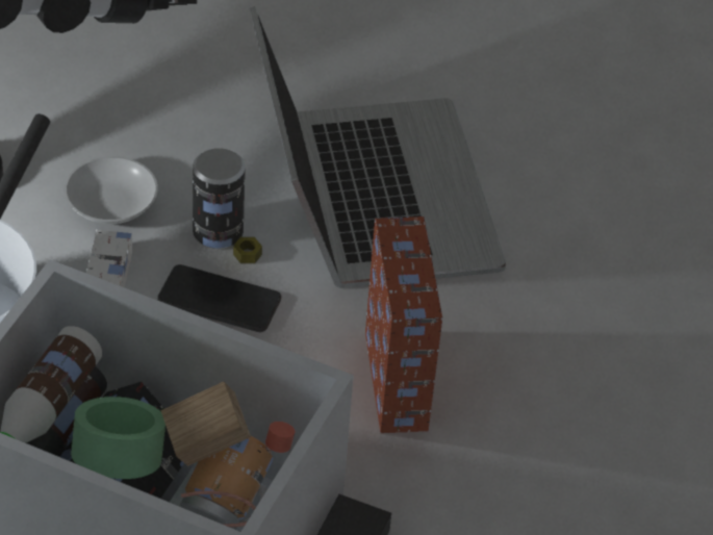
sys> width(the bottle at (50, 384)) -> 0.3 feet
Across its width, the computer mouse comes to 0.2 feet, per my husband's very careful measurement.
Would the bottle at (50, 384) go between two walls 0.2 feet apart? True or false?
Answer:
False.
